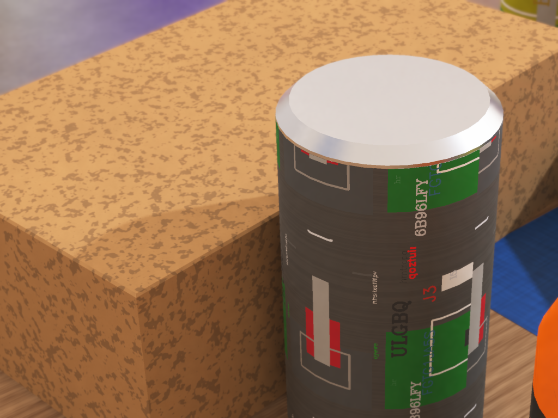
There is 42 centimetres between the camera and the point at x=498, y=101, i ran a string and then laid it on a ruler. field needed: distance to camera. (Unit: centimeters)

It's 42 centimetres.

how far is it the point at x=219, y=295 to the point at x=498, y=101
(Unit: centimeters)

12.2 centimetres

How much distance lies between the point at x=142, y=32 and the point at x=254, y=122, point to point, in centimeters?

Straight line: 227.8 centimetres.

